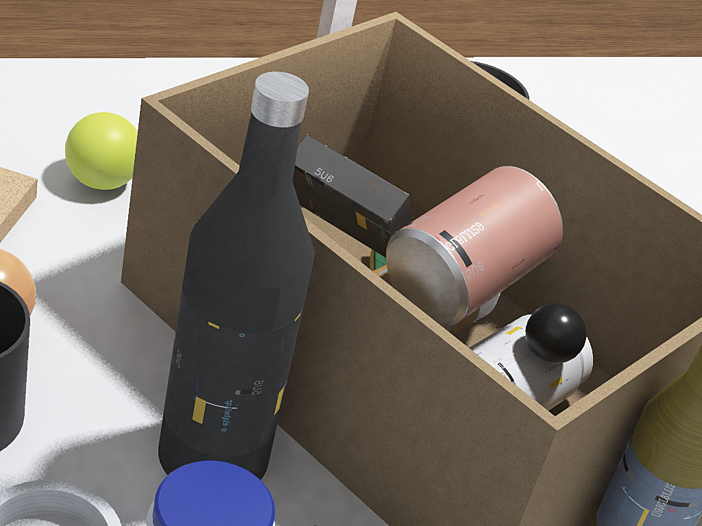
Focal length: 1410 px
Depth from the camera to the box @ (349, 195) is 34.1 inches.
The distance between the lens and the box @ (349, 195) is 34.1 inches.
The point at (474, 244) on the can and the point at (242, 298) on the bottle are 6.3 inches apart.
